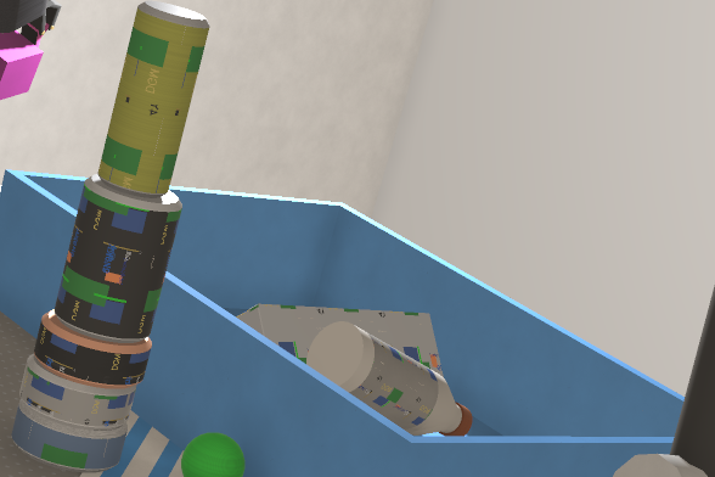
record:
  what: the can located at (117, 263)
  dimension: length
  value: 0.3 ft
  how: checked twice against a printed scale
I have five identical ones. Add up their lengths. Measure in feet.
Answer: 1.5 ft
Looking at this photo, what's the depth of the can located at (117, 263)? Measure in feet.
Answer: ~4.2 ft
